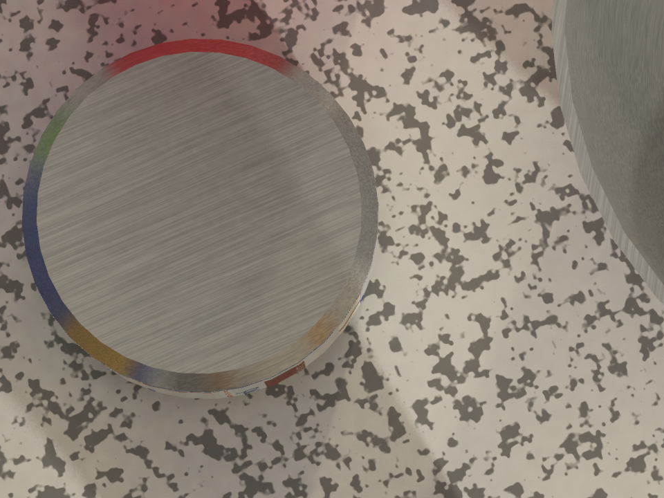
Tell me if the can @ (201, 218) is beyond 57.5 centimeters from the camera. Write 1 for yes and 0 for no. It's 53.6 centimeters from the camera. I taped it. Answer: 0
